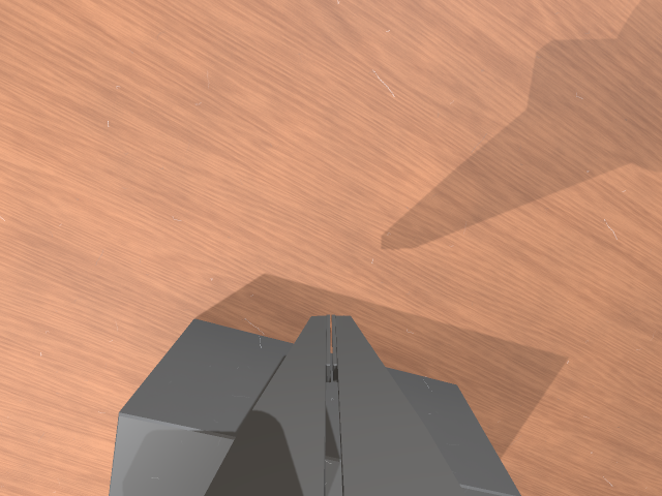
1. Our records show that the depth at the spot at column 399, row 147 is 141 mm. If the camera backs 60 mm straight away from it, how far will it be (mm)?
201 mm
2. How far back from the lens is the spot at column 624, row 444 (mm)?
207 mm
